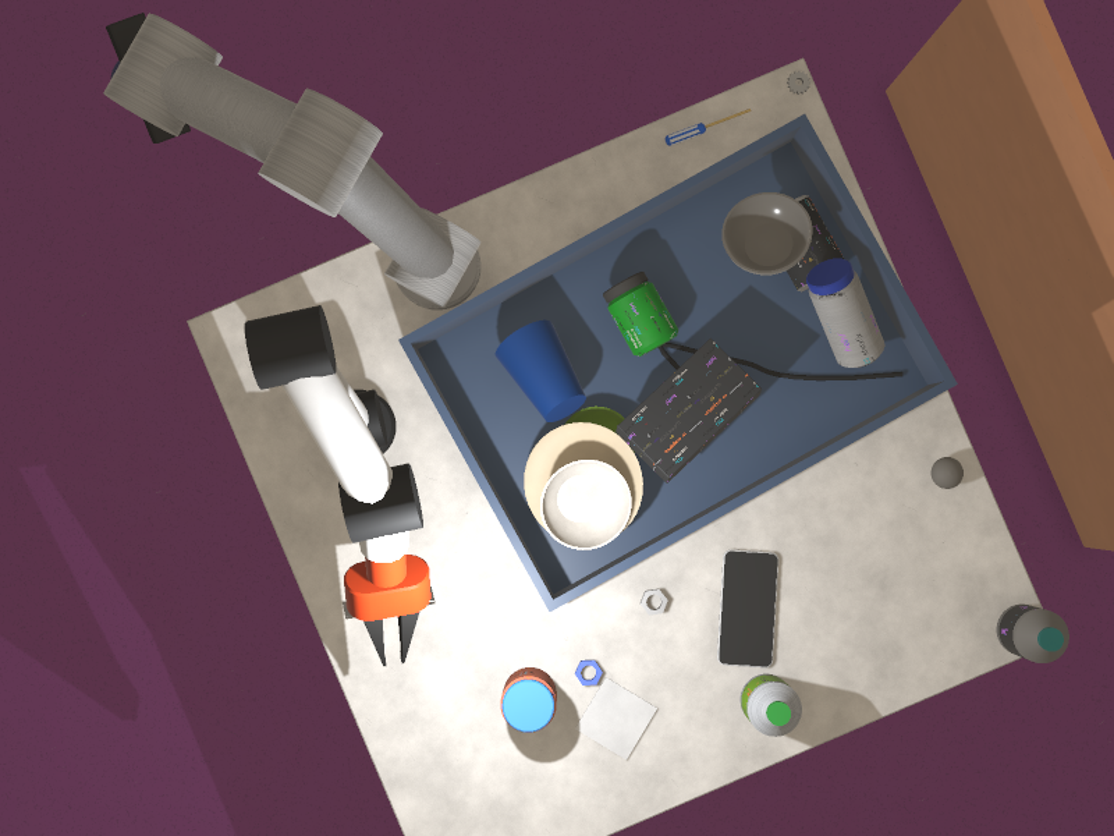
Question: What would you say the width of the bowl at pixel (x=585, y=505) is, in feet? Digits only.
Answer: 0.4

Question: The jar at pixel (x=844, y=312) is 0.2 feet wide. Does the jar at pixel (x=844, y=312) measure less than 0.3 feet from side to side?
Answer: yes

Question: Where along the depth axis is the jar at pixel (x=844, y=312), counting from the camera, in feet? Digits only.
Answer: 7.6

